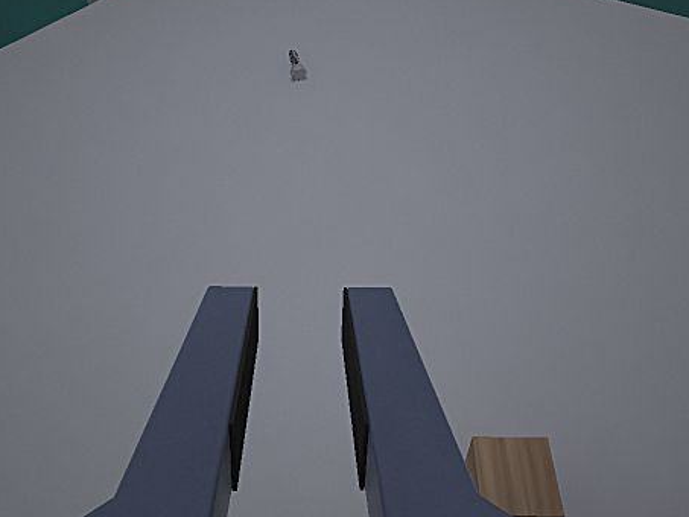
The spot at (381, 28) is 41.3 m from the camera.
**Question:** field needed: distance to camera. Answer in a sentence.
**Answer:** It looks closer to 41.3 cm, so I'd double-check that 41.3 m.

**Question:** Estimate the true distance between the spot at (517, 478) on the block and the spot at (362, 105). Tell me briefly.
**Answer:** They're about 24.5 cm apart.

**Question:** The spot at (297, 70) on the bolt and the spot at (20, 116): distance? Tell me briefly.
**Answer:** I'd say 19.1 cm.

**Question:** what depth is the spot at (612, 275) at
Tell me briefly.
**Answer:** The depth is 25.8 cm.

